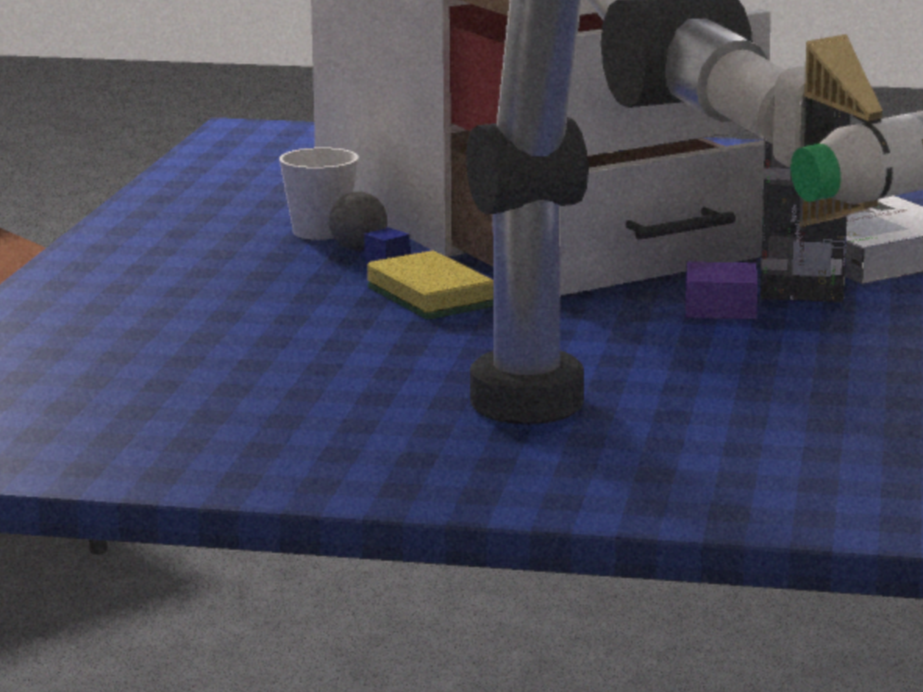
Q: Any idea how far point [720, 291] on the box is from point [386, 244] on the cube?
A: About 0.33 meters, straight-line.
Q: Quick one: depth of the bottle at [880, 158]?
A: Around 1.22 meters.
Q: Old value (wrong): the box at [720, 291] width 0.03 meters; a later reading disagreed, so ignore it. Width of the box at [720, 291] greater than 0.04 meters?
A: yes
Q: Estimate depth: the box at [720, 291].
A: Depth: 1.98 meters.
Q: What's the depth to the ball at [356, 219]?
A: 2.16 meters from the camera.
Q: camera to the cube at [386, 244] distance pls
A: That's 2.12 meters.
